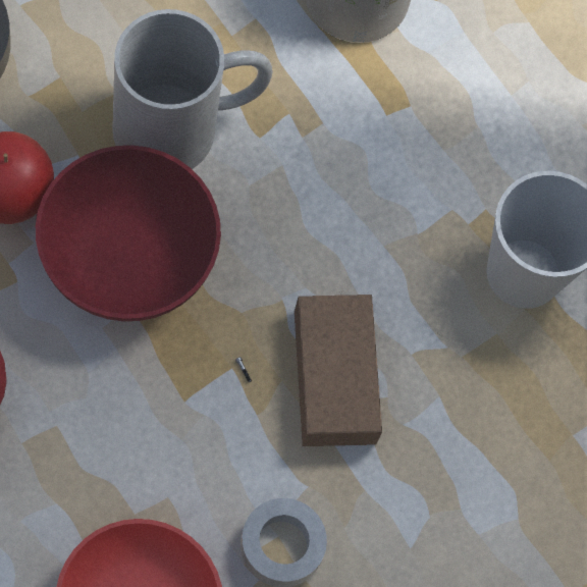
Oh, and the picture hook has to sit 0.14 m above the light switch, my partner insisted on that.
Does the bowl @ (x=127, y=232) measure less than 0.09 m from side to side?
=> no
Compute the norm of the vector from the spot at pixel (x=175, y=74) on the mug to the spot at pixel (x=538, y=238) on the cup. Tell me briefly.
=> 0.27 m
